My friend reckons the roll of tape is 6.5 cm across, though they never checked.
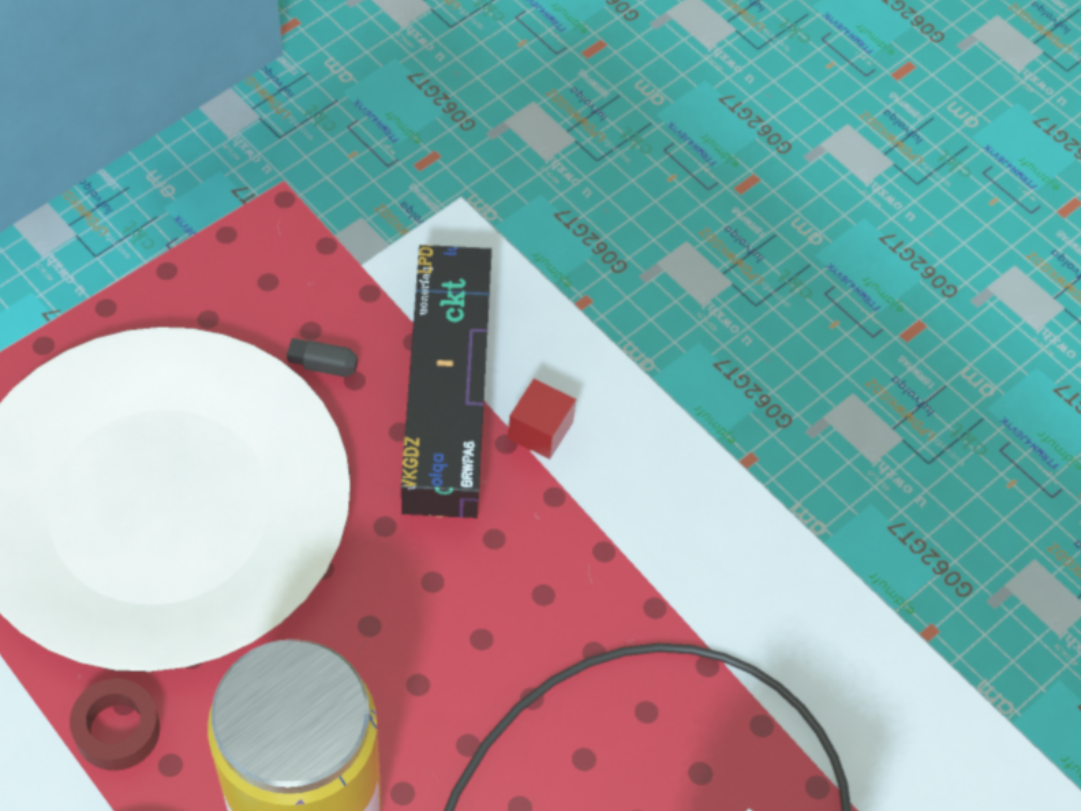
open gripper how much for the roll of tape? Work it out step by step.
Distance ≈ 113.5 cm
Edge pixels: (74, 738), (156, 710)
Size in the image = √((156 - 74)² + (738 - 710)²) = 87 px
Focal length ≈ 1920 px
Real size = distance · size in the image / focal length = 113.5 · 87 / 1920 = 5.1 cm
